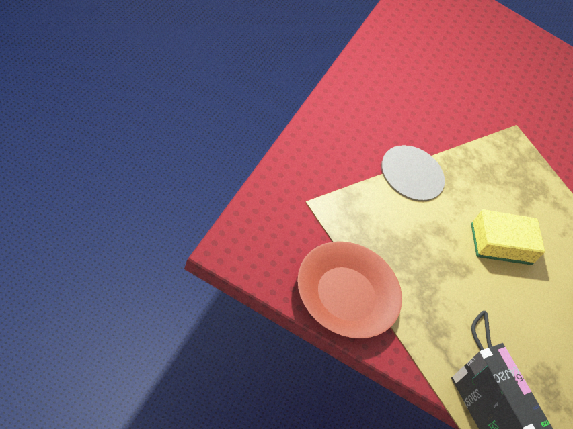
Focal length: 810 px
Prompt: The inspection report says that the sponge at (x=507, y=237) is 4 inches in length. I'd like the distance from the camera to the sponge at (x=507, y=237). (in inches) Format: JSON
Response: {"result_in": 45}

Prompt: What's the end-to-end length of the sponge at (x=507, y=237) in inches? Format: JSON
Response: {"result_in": 4}

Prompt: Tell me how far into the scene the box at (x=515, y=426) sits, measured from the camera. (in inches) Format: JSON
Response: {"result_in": 37}

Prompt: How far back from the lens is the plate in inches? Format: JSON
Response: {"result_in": 41}

